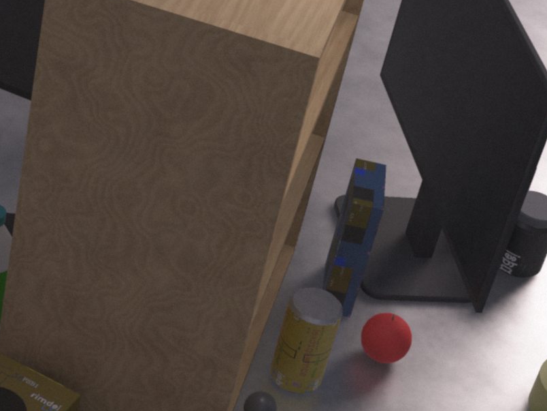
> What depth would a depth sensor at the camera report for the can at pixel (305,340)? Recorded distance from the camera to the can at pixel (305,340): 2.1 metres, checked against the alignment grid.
Seen from the camera, the can at pixel (305,340) lies at a depth of 2.1 metres.
